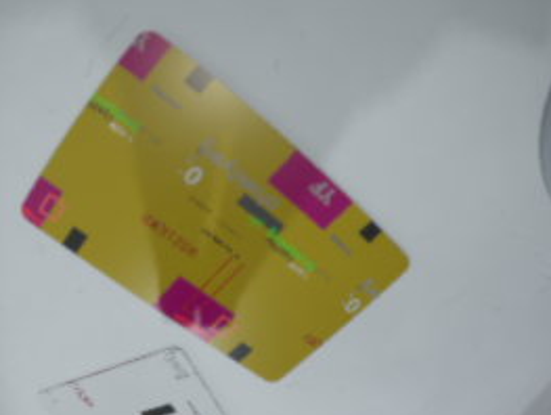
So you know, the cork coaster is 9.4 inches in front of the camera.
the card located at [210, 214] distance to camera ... 4 inches
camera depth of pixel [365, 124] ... 4 inches
